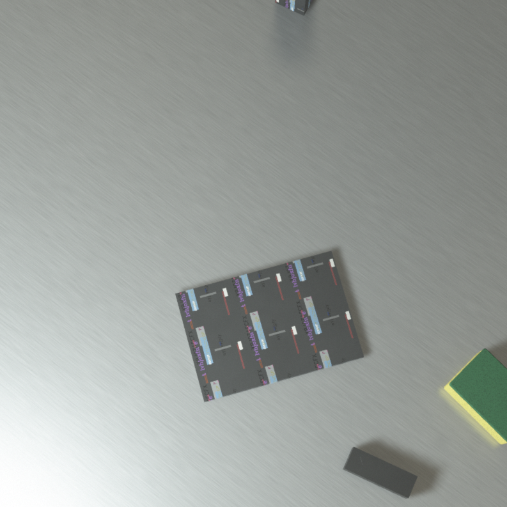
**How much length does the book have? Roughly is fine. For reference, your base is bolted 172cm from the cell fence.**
approx. 20cm

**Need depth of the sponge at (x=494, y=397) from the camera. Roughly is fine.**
approx. 121cm

